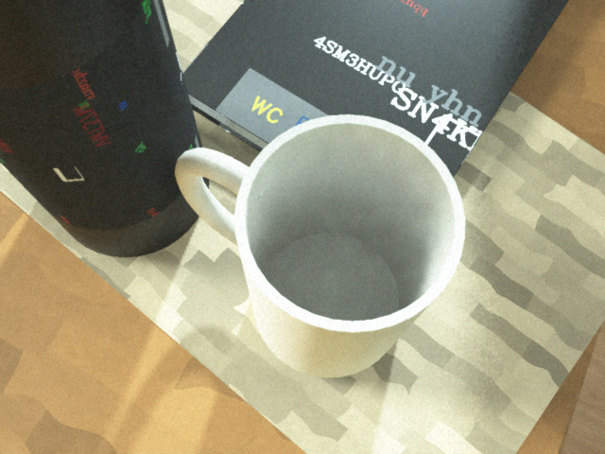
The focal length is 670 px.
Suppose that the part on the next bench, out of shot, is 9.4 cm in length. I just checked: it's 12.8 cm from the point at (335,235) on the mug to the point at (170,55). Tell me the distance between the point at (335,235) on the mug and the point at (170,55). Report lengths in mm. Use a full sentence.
The Euclidean distance from the point at (335,235) on the mug to the point at (170,55) measures 128 millimeters.
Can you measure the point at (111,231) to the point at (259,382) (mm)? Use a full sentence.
As the crow flies, the point at (111,231) to the point at (259,382) is 93 millimeters.
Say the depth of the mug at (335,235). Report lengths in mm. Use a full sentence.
The depth of the mug at (335,235) is 316 millimeters.
